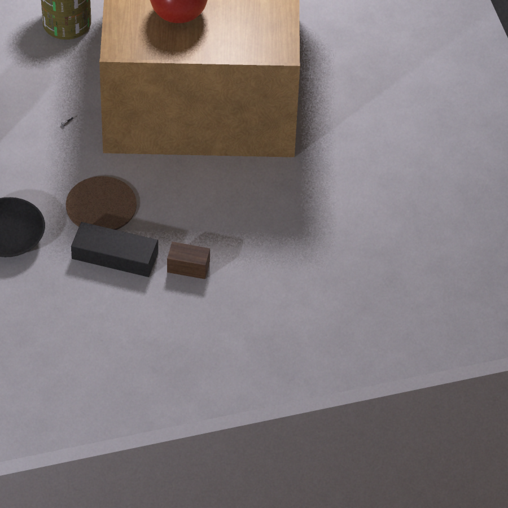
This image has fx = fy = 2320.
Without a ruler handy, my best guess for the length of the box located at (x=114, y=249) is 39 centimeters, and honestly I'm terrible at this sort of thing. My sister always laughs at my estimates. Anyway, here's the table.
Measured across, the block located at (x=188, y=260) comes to 6 centimeters.
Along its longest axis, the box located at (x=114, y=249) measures 12 centimeters.
